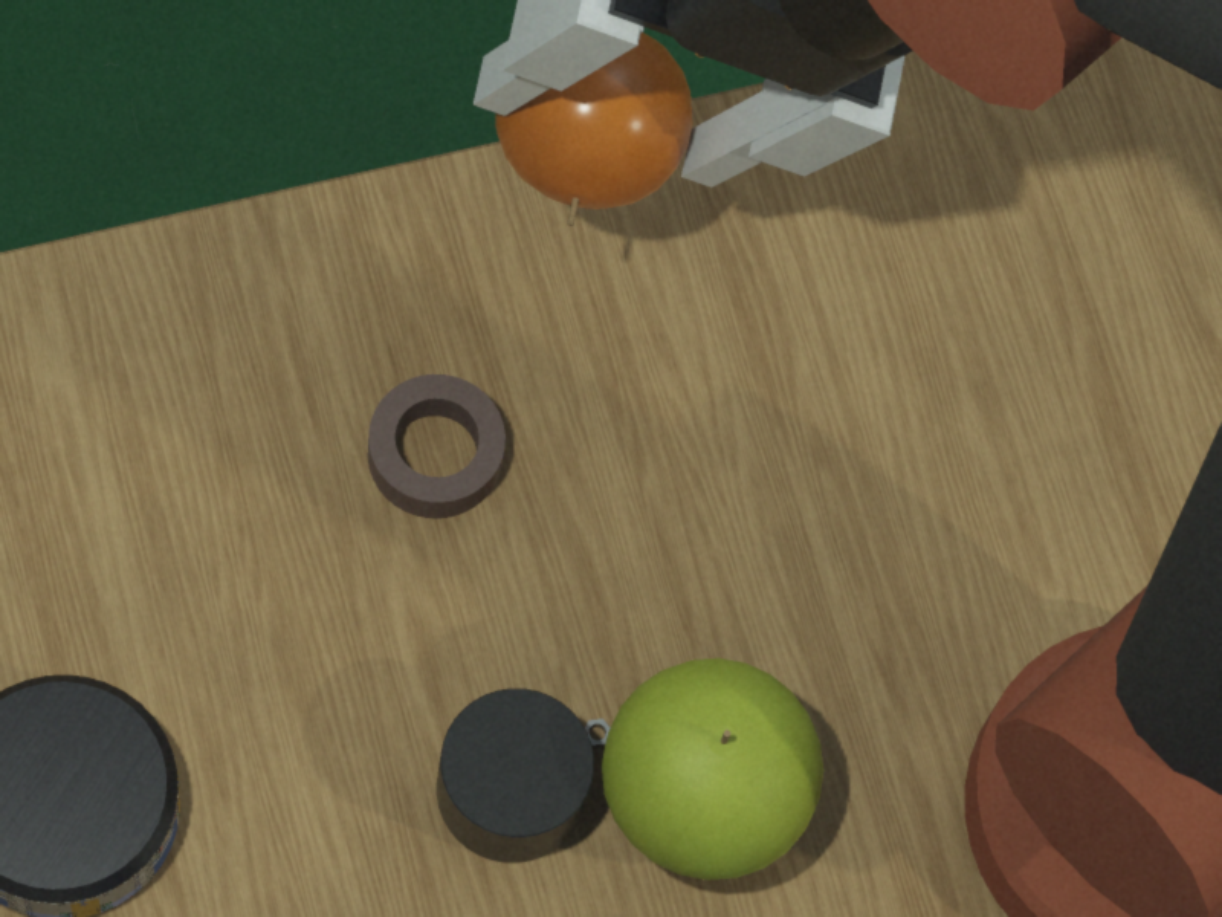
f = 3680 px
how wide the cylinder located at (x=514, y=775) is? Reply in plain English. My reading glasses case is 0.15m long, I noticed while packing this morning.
Approximately 0.05m.
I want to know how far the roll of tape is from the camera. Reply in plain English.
It's about 1.41m away.
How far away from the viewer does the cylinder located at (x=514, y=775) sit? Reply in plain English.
That's 1.34m.
